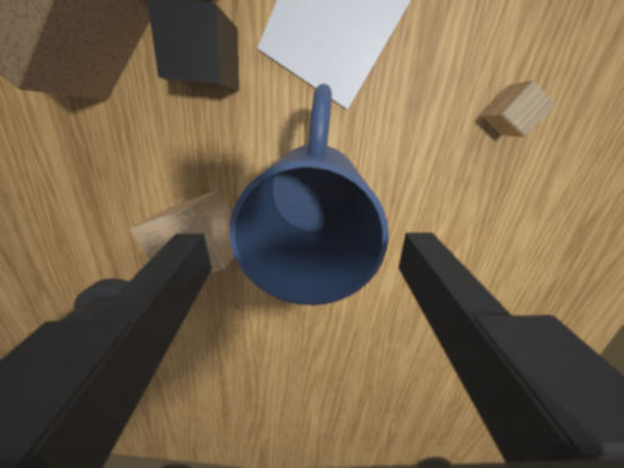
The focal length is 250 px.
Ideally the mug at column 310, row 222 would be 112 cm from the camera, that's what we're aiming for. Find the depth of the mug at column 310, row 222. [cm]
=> 23.8 cm
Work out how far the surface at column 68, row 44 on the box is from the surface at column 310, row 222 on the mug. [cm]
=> 19.9 cm
